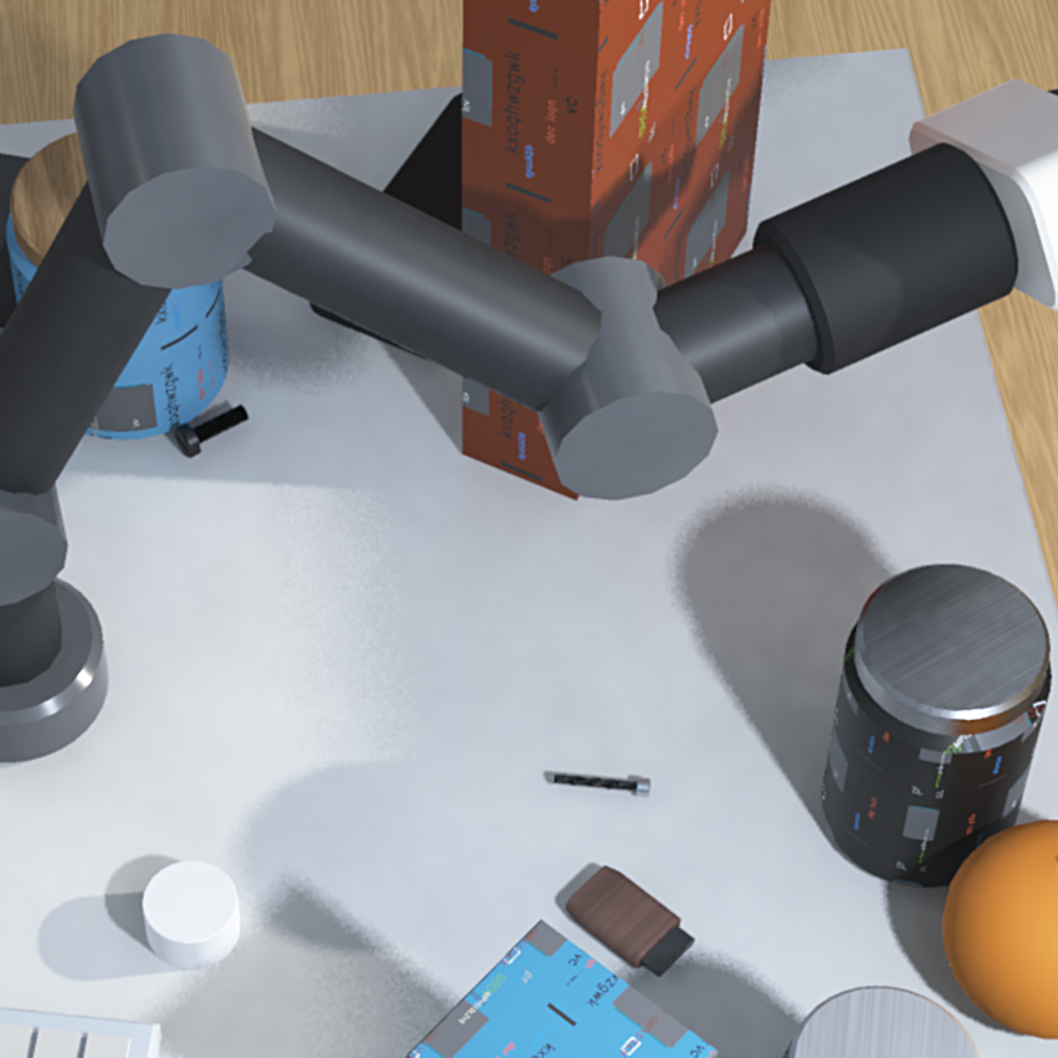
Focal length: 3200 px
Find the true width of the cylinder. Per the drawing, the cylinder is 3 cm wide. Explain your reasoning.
Real size: about 3.0 cm (given)
Answer: 3.0 cm
